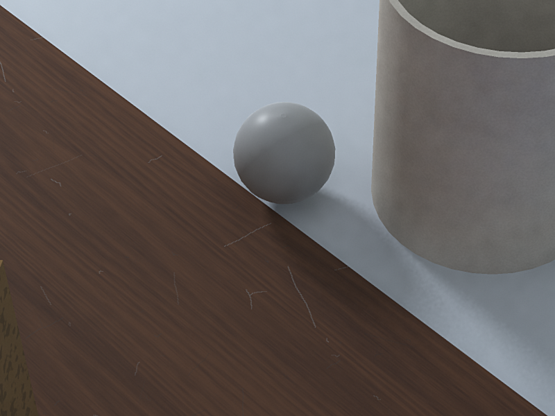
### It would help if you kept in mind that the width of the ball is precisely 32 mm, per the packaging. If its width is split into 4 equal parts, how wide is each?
8 mm.

